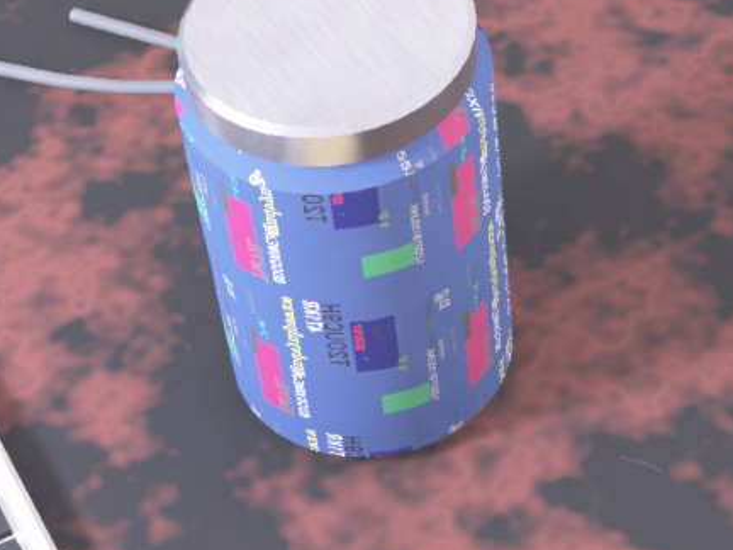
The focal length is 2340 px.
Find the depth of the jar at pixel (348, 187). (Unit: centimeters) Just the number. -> 62.7
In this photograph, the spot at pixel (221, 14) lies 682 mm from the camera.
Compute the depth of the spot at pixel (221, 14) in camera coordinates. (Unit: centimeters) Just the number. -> 68.2
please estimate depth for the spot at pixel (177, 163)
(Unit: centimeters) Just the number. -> 85.8
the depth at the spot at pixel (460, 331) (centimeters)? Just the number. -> 72.6
